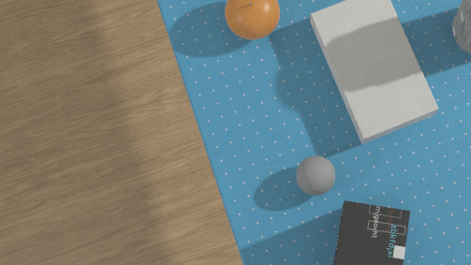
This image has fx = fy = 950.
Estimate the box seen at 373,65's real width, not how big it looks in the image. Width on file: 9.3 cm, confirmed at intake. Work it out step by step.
Physical size = 9.3 cm (as stated)
No estimate is needed, so the answer is 9.3 cm.
